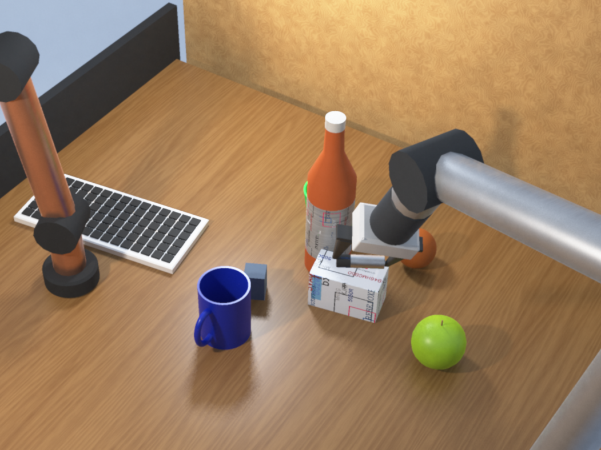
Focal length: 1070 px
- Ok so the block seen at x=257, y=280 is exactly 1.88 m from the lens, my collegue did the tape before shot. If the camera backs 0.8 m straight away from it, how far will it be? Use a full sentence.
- That comes to 2.68 m.
